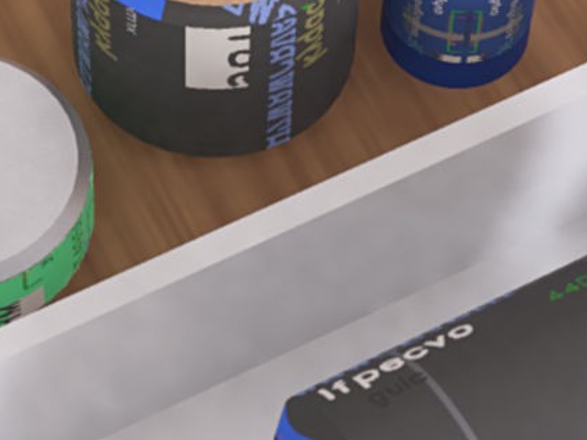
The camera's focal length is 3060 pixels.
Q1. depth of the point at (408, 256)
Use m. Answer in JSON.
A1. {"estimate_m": 0.9}

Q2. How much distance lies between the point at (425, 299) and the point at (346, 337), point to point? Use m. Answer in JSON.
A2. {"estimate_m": 0.028}

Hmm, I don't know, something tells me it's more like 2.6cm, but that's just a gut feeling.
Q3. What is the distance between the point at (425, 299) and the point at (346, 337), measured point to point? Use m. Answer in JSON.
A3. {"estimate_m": 0.028}

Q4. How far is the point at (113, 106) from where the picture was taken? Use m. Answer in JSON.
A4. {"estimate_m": 0.939}

